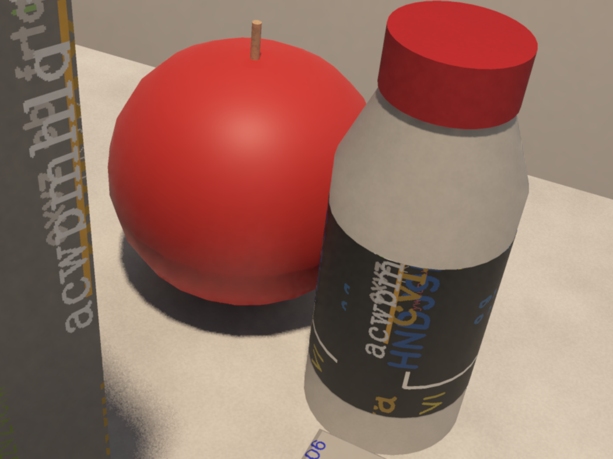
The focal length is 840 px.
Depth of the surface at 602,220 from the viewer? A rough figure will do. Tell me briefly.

Looks like 30 centimeters.

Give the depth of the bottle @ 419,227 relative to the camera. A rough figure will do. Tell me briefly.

About 17 centimeters from the camera.

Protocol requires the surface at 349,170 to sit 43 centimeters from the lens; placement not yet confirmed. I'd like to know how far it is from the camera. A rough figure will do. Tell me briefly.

18 centimeters, roughly.

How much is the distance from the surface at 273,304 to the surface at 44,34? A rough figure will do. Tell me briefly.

Around 17 centimeters.

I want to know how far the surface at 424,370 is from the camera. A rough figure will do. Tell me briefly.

Looks like 20 centimeters.

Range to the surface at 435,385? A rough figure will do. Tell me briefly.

Somewhere near 20 centimeters.

